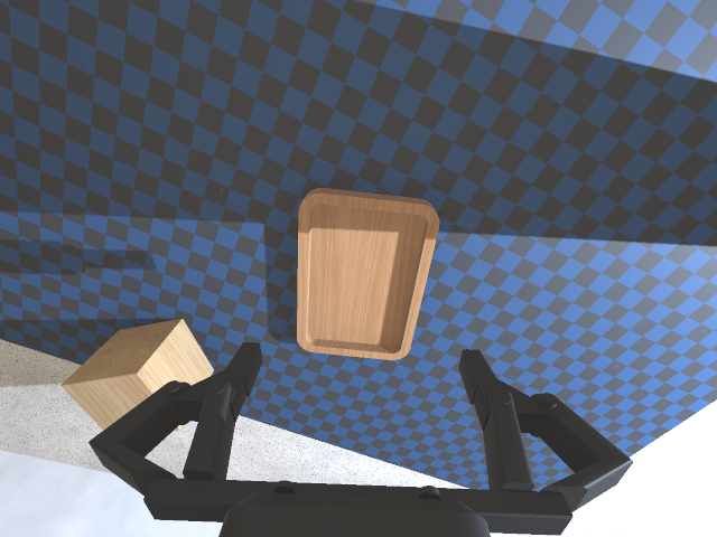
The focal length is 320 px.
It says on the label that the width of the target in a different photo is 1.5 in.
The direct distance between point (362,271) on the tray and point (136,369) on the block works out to 5 in.
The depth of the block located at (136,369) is 7 in.
